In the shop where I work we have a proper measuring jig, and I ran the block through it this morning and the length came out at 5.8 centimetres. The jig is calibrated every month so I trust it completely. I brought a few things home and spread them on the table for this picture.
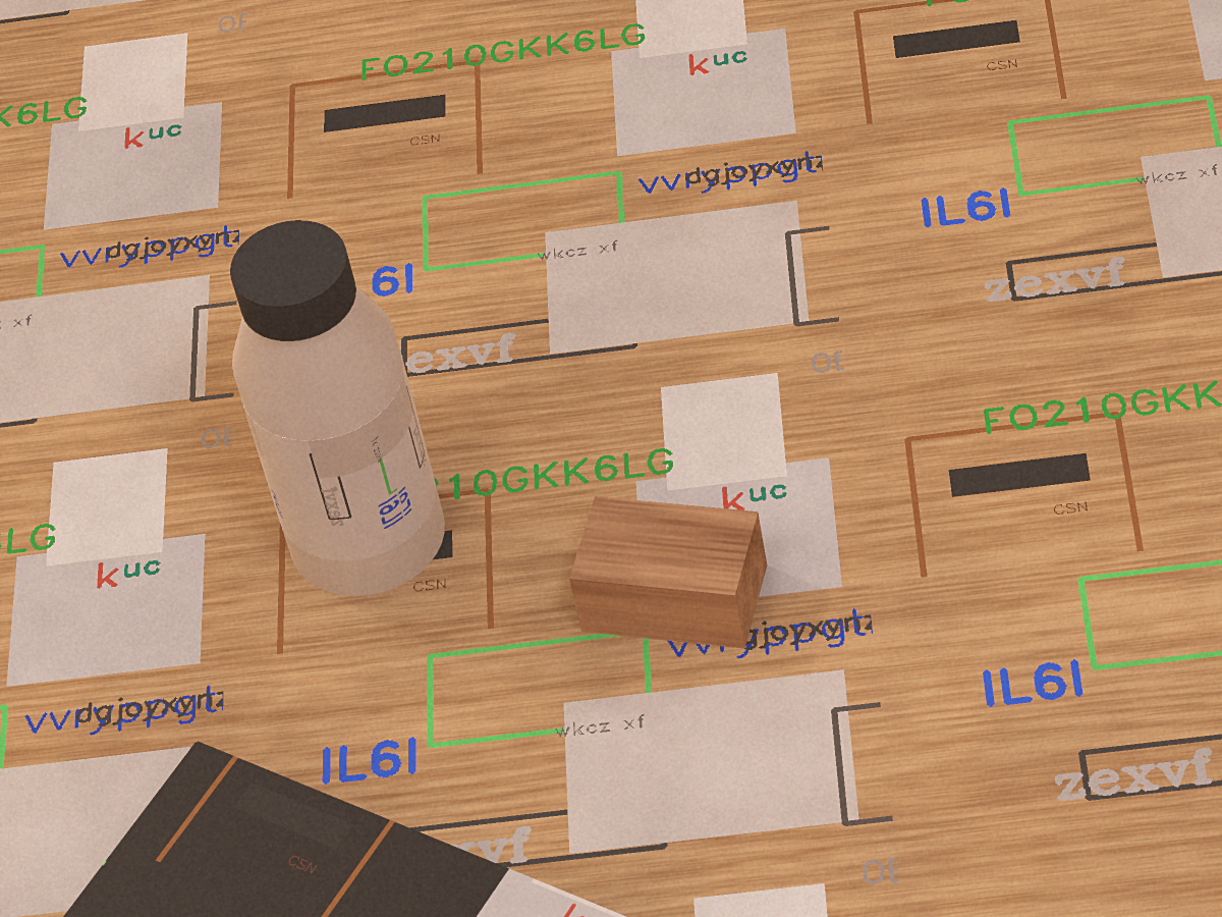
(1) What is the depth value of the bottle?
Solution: 116 centimetres.
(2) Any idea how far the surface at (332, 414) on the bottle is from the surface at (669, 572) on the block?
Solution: 11.3 centimetres.
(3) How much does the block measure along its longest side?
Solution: 5.8 centimetres.
